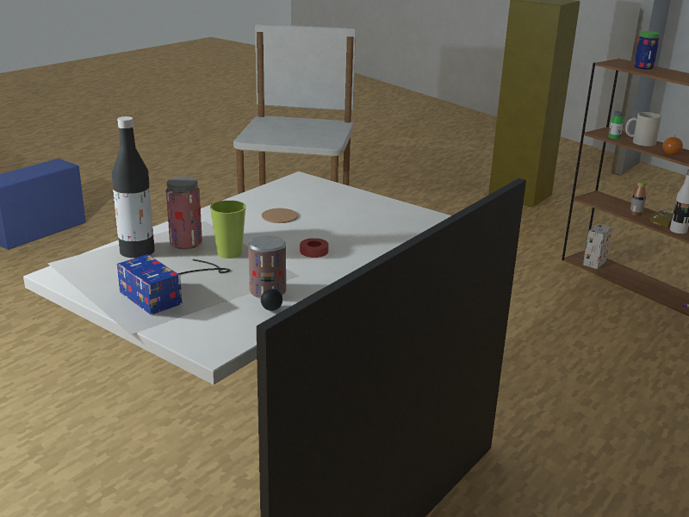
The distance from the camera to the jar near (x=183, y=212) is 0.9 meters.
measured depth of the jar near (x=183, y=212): 0.9 meters.
